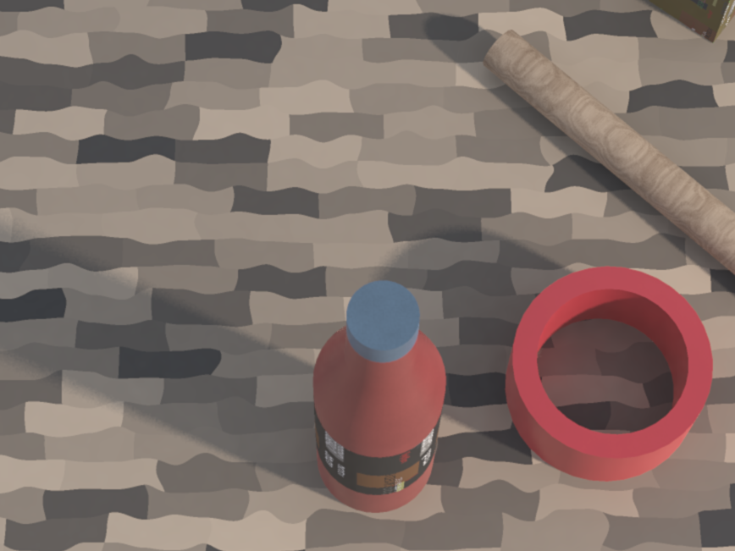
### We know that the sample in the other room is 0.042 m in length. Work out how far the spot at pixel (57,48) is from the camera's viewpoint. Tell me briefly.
I'd say 1.109 m.

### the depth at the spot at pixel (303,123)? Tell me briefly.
The depth is 1.096 m.

